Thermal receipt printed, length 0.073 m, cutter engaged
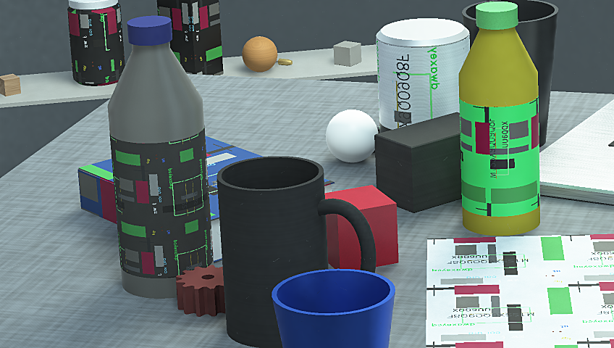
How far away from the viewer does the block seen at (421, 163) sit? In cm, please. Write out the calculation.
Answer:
True span ≈ 6.4 cm
Edges: (376, 165), (460, 161)
Apparent span = √((460 - 376)² + (165 - 161)²) = 84 px
Focal length ≈ 2180 px
Distance = focal length × true span / apparent span = 2180 × 6.4 / 84 = 166.1 cm
